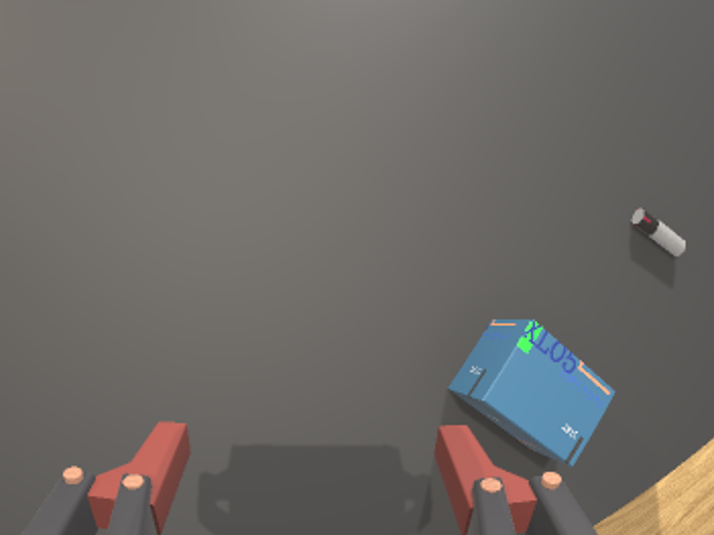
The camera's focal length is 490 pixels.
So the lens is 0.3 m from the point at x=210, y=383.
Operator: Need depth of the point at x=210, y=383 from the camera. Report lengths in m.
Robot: 0.3 m
